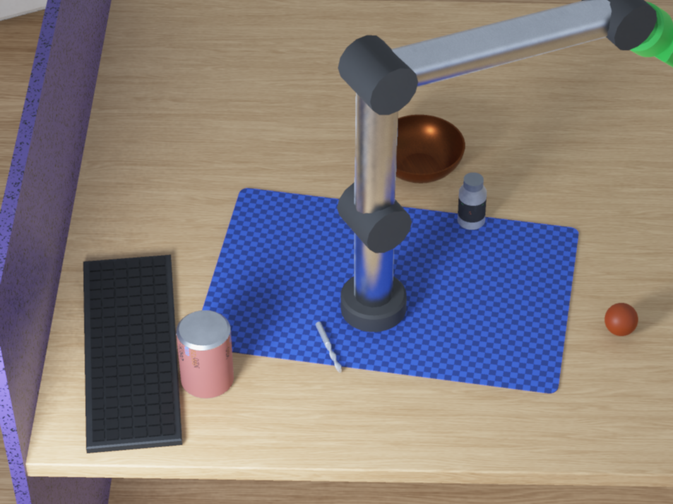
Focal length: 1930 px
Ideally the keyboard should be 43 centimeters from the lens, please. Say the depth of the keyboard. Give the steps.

Physical span ≈ 12.9 cm
Opposite edges: (84, 356), (176, 351)
Span in the image = sqrt((176 - 84)^2 + (356 - 351)^2) = 92 px
Depth = focal length * physical span / span in the image = 1930 * 12.9 / 92 = 270.6 cm
